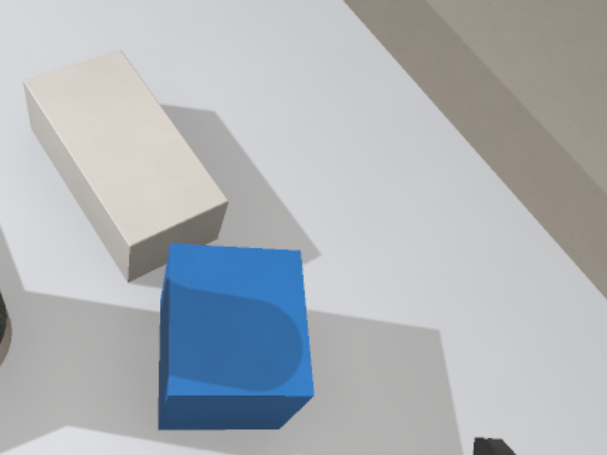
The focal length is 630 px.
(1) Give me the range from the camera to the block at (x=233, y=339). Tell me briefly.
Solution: In camera coordinates, the block at (x=233, y=339) has a depth of 210 mm.
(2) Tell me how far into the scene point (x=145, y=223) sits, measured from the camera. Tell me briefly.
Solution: The range from the camera to point (x=145, y=223) is 243 mm.
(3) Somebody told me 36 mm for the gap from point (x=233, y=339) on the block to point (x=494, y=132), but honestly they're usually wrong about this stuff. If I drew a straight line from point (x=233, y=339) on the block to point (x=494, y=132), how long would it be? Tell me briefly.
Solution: The Euclidean distance from point (x=233, y=339) on the block to point (x=494, y=132) measures 1375 mm.
